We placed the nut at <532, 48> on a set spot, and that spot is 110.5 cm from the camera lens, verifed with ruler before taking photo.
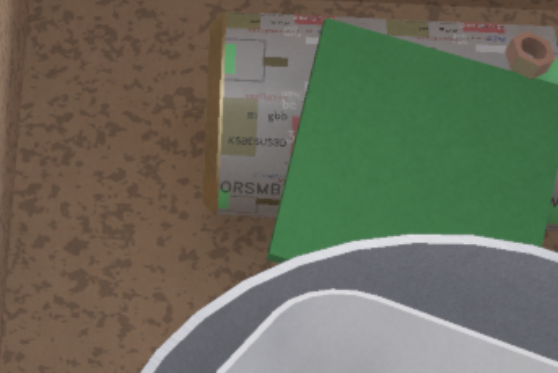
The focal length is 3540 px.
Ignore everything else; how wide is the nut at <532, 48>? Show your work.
Distance from the camera ≈ 110.5 cm (from the question)
Edge pixels: (509, 45), (550, 65)
Size in pixels = √((550 - 509)² + (65 - 45)²) = 46 px
Real size = distance from the camera × size in pixels / focal length = 110.5 × 46 / 3540 = 1.4 cm
